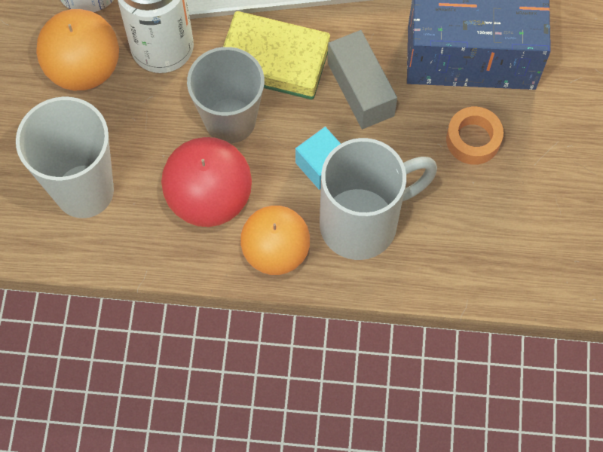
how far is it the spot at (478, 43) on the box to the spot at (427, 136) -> 102 millimeters
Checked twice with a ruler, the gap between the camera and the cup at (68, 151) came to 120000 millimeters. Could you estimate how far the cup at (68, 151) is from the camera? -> It looks closer to 1097 millimeters, so I'd double-check that 120000 millimeters.
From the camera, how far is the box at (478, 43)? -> 1089 millimeters
